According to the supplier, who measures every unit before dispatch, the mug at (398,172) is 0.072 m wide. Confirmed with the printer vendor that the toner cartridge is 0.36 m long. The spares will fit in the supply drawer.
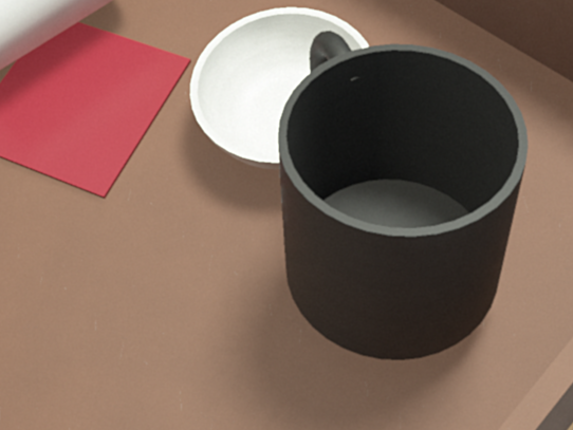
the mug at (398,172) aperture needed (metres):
0.072
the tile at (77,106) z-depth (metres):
0.45
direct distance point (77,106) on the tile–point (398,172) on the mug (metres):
0.145
